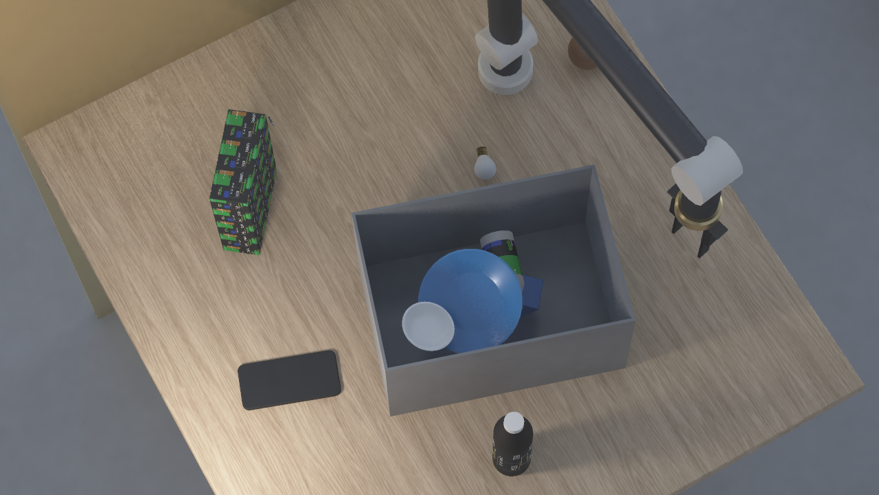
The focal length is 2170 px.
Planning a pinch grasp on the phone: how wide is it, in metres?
The width of the phone is 0.07 metres.
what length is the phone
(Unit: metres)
The longest visible dimension of the phone is 0.16 metres.
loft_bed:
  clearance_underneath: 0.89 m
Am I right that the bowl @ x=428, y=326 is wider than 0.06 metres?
Yep
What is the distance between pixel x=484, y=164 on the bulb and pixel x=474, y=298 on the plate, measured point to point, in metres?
The distance from pixel x=484, y=164 on the bulb to pixel x=474, y=298 on the plate is 0.3 metres.
